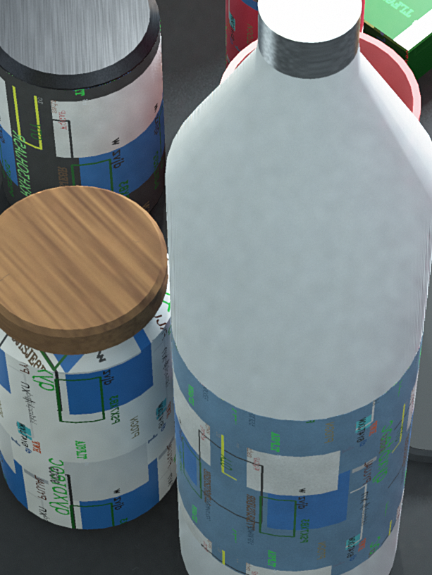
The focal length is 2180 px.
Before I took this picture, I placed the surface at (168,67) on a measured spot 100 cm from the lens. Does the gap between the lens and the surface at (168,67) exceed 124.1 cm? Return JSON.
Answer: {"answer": false}
